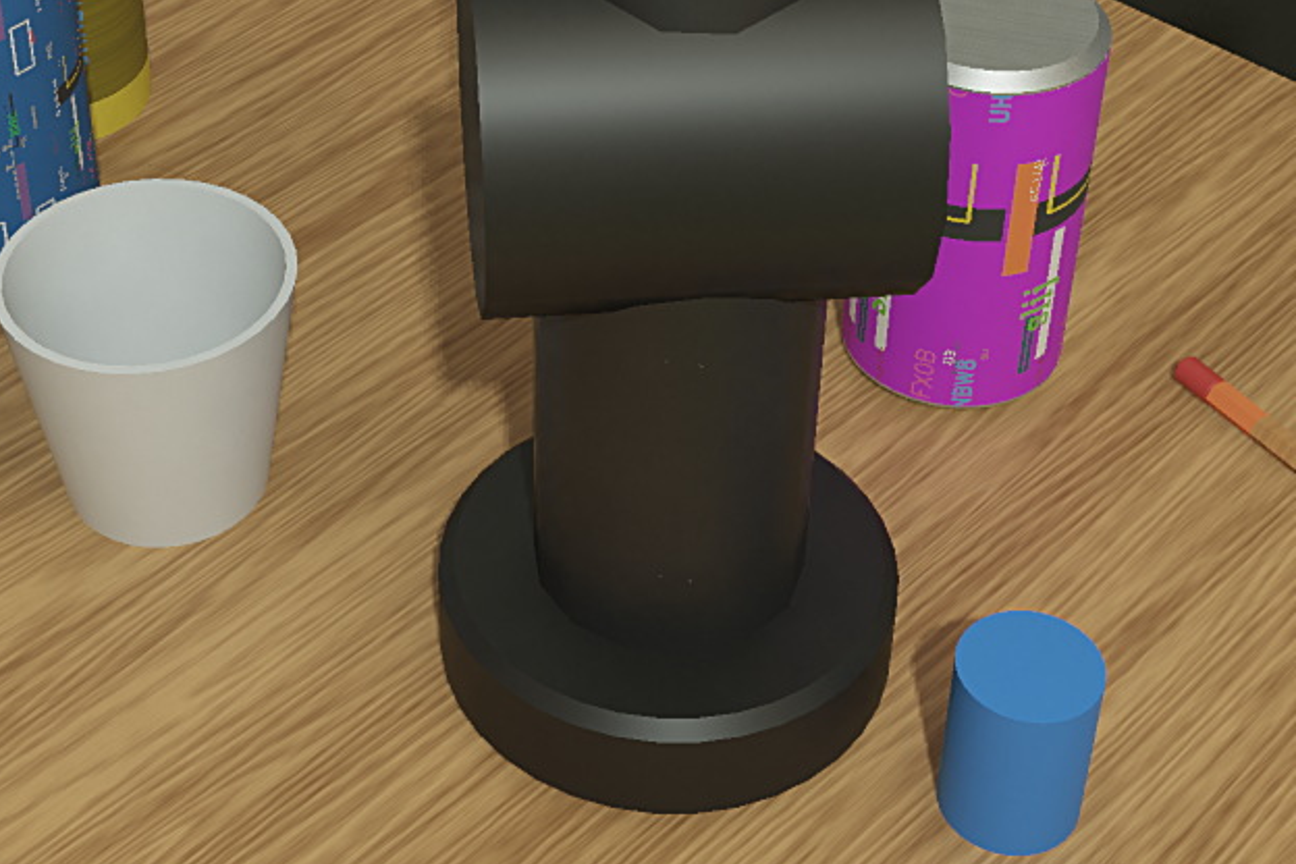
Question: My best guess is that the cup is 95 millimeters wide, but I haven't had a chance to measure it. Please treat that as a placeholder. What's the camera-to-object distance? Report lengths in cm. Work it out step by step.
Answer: Real size ~ 7.6 cm
Edges: (34, 409), (292, 306)
Size in pixels = sqrt((292 - 34)**2 + (409 - 306)**2) = 278 px
Focal length ~ 2590 px
Depth = focal length * real size / size in pixels = 2590 * 7.6 / 278 = 70.8 cm
